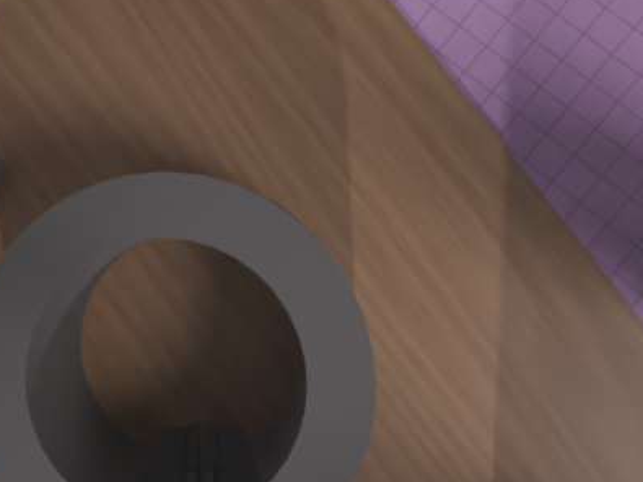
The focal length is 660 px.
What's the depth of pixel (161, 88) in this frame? about 0.217 metres
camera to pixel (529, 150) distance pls about 0.227 metres
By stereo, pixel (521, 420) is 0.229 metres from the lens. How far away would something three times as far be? 0.687 metres
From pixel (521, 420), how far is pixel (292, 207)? about 0.1 metres
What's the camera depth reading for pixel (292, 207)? about 0.222 metres
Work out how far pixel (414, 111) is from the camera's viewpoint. about 0.222 metres
